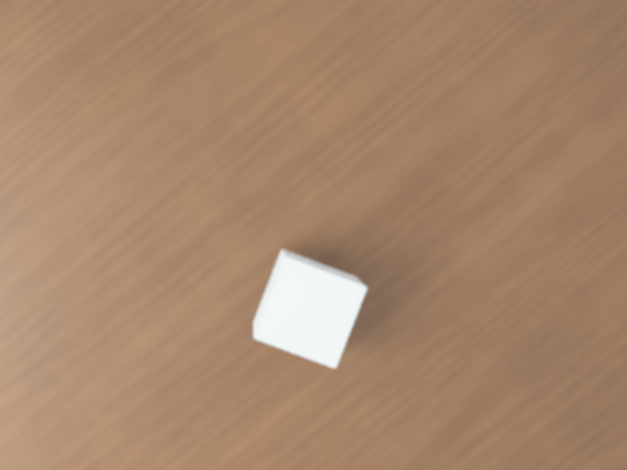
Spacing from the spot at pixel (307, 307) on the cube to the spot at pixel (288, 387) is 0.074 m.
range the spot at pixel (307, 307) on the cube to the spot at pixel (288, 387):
0.074 m
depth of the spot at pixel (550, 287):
0.59 m
